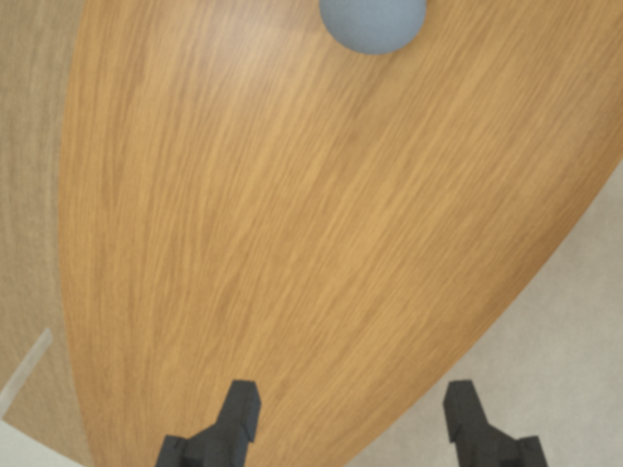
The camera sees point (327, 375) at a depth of 45.9 centimetres.
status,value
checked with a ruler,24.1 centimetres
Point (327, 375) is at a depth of 24.1 centimetres.
